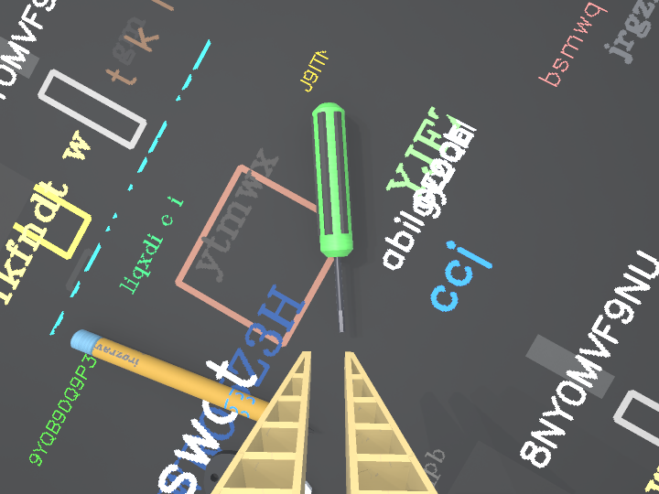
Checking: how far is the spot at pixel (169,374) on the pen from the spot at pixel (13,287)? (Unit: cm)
9.5

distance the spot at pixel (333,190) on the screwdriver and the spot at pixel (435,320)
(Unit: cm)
7.7

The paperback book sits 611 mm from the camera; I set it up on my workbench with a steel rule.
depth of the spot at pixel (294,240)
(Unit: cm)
20.5

